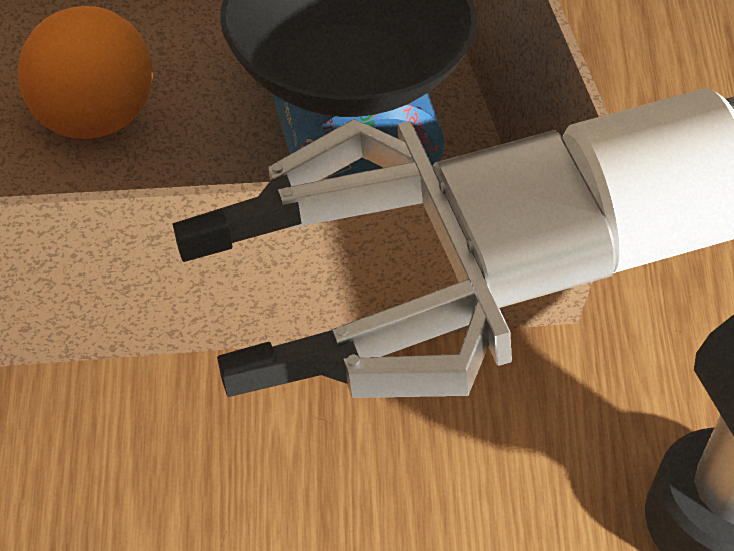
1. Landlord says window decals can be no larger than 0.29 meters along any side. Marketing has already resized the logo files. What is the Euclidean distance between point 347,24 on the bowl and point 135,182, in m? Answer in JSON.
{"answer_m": 0.148}
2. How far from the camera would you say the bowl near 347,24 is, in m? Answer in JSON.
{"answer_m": 1.203}
